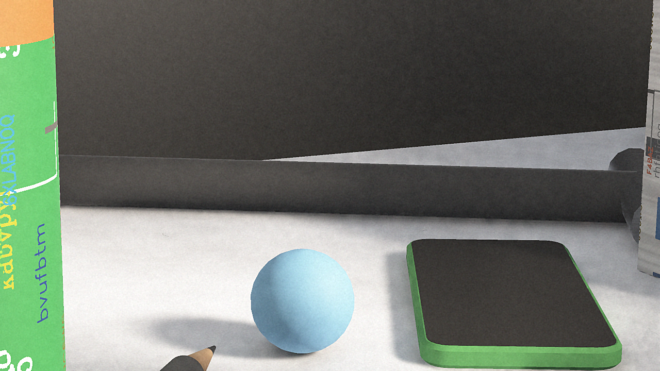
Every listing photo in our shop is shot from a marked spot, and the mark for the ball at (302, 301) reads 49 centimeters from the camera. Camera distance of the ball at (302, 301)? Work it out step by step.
Distance ≈ 49.0 cm (your figure)
No estimate is needed, so the answer is 49.0 cm.
